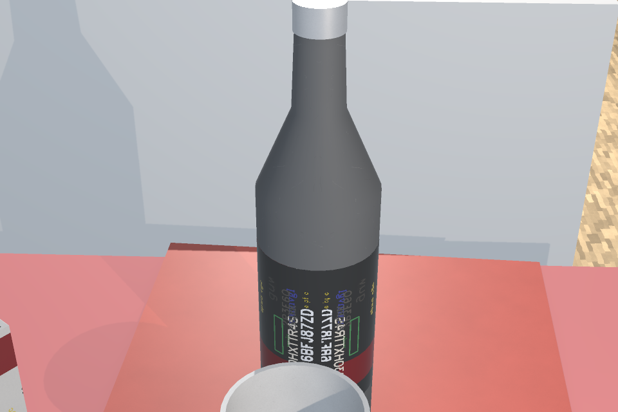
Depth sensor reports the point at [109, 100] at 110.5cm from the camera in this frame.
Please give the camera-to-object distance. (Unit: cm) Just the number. 110.5
